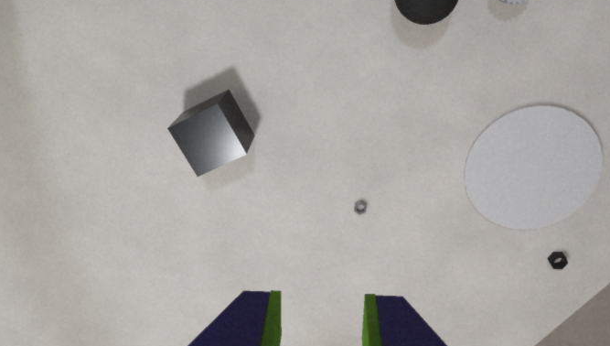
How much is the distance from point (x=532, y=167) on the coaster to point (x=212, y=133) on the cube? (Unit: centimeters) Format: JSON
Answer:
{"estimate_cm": 24.3}
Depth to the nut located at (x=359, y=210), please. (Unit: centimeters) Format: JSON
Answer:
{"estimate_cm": 43.1}
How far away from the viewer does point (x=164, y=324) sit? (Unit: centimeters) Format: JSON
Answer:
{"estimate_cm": 49.1}
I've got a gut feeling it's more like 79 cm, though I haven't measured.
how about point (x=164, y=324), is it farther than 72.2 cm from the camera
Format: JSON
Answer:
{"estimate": false}
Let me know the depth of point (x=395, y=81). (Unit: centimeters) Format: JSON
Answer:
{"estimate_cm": 39.1}
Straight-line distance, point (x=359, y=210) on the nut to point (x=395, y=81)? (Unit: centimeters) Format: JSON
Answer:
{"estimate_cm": 10.9}
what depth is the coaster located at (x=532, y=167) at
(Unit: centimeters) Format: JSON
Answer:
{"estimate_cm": 40.6}
